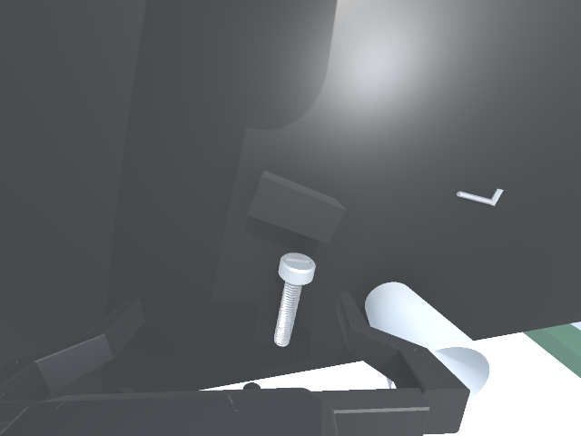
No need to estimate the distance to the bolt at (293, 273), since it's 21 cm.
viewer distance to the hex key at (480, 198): 22.7 cm.
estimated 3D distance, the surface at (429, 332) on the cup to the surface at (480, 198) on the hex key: 14.9 cm.
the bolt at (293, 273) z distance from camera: 21 cm.
